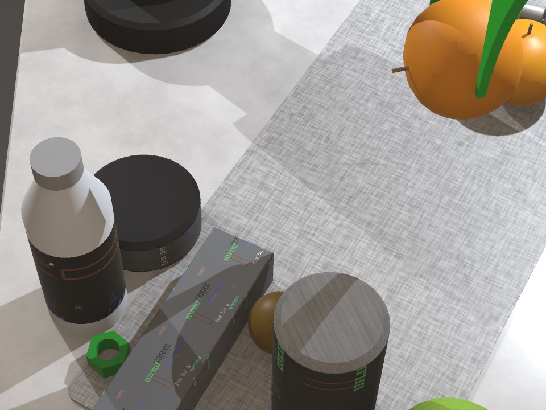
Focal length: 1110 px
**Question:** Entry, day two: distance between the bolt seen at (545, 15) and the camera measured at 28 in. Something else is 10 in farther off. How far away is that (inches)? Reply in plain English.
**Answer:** That would be 38 in.

